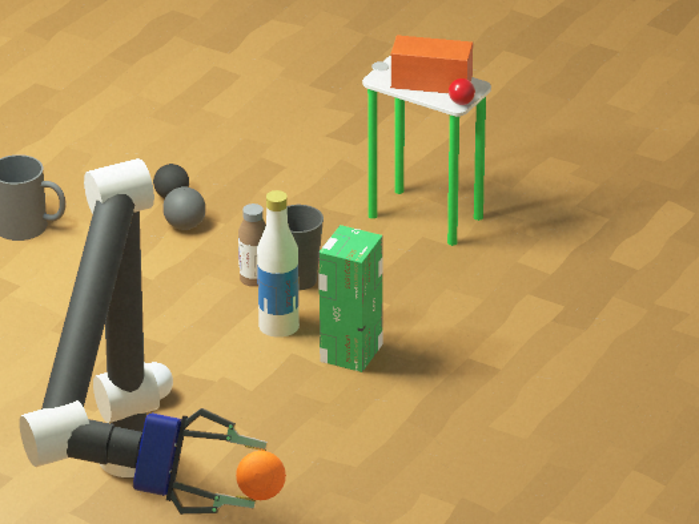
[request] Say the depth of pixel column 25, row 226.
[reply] 506 cm.
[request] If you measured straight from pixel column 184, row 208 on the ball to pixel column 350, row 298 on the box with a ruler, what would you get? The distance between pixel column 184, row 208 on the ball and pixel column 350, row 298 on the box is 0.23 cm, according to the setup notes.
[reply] 0.23 cm can't be right. It looks like about 44 cm.
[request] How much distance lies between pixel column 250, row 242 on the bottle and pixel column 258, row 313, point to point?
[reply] 12 cm.
